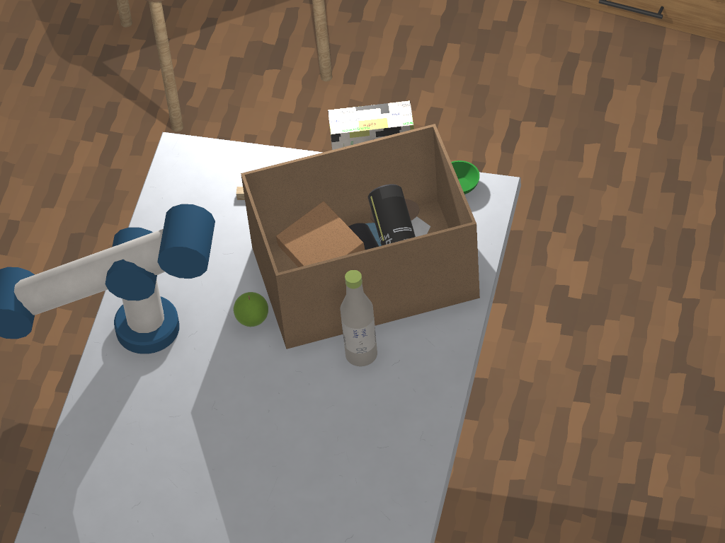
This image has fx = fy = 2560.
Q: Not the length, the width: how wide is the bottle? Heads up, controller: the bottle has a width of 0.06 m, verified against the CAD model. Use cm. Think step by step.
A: True size = 6.0 cm, as given
So the width is 6.0 cm.
